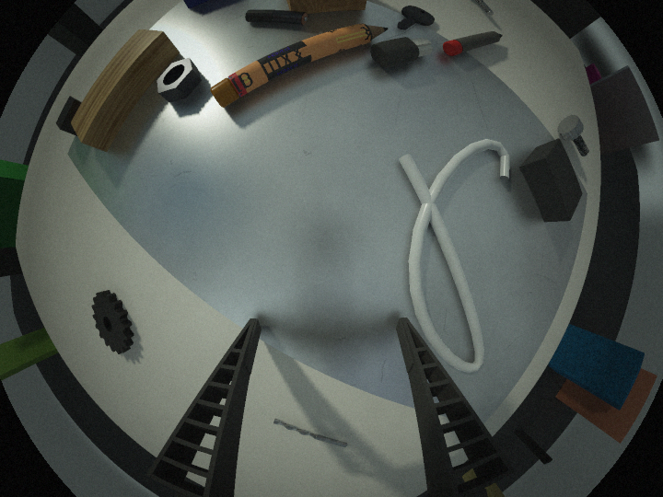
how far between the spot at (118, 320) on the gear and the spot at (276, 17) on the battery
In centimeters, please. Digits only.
22.8
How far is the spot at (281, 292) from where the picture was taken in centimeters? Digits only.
10.2
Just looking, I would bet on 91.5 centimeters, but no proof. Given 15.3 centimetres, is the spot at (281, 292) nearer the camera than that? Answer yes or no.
Yes.
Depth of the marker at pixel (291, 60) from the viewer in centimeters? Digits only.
8.5
